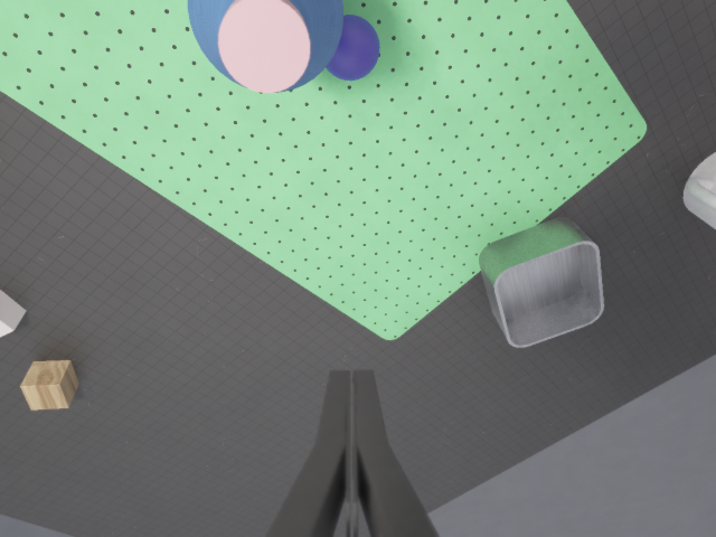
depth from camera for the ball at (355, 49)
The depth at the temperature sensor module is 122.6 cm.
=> Somewhere near 33 cm.
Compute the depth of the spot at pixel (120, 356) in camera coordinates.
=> Around 51.4 cm.
